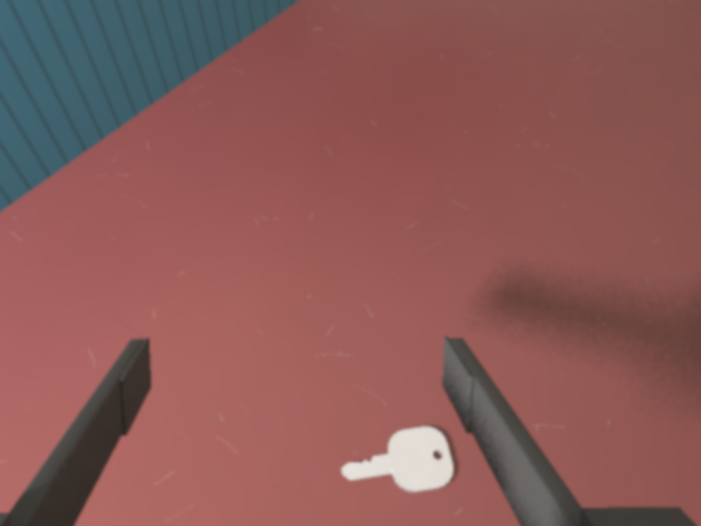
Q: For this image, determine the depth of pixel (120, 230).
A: 33.2 centimetres
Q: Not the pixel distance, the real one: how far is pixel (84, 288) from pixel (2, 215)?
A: 7.4 centimetres
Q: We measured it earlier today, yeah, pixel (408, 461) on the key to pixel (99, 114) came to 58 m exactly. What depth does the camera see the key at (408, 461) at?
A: 26.5 centimetres
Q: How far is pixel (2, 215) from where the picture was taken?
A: 33.8 centimetres
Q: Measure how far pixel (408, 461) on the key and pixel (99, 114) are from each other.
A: About 57.6 centimetres, going by the photo. Is 58 m a typo?
